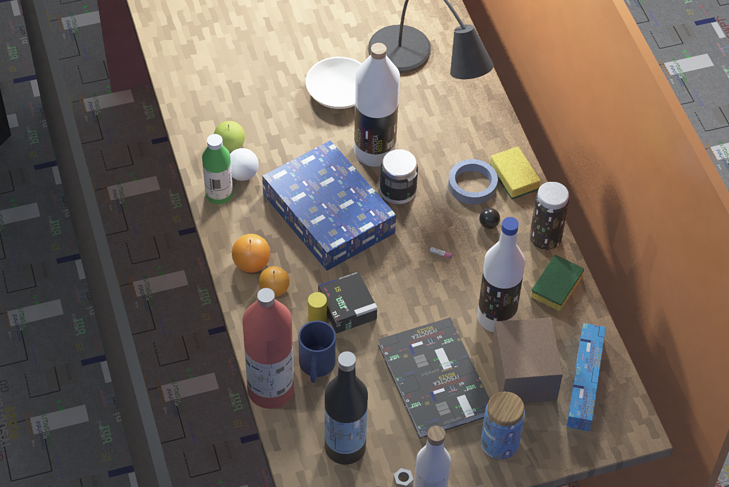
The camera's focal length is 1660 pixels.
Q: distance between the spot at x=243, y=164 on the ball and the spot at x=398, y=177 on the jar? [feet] ~1.1 feet
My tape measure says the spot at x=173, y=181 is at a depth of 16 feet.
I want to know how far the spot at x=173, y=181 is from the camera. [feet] The stated value is 16 feet.
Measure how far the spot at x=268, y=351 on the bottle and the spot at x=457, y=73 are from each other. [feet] 2.6 feet
